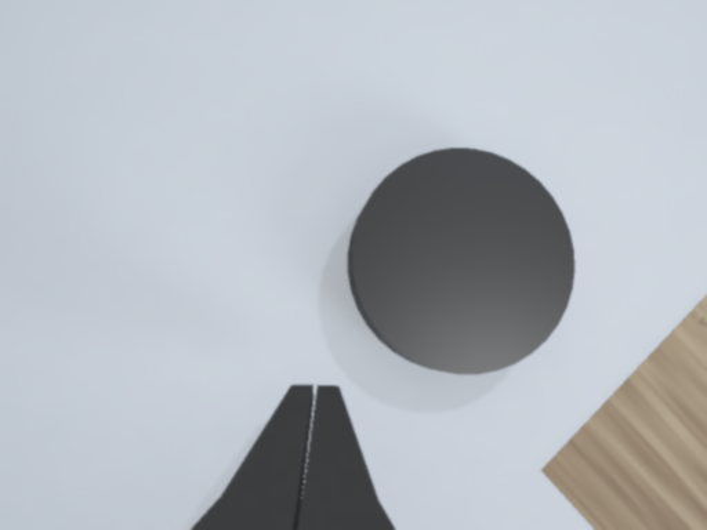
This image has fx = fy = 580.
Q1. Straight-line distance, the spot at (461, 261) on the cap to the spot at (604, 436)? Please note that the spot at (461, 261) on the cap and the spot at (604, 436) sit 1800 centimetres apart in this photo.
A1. Roughly 5.9 centimetres. The 1800 centimetres figure must have the wrong number or unit.

